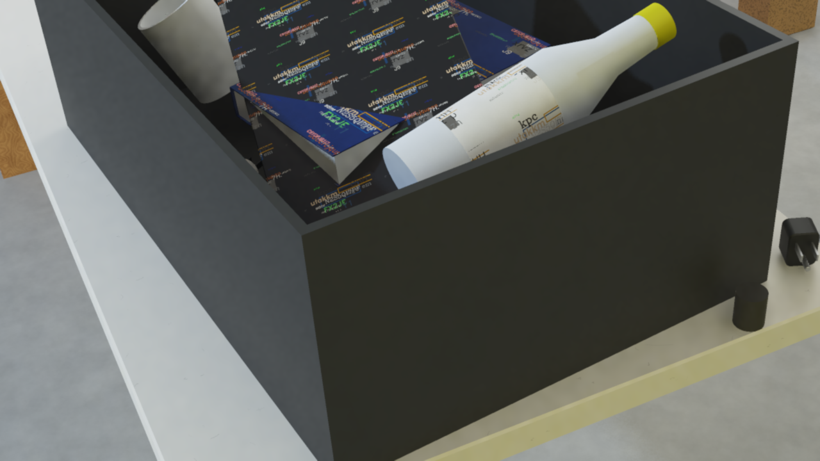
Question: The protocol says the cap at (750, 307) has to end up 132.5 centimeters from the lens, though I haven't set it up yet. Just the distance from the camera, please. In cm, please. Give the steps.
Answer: Physical span ~ 3.8 cm
Endpoints: (747, 331), (753, 282)
Span in pixels = sqrt((753 - 747)**2 + (331 - 282)**2) = 49 px
Focal length ~ 1250 px
Distance = focal length * physical span / span in pixels = 1250 * 3.8 / 49 = 96.9 cm
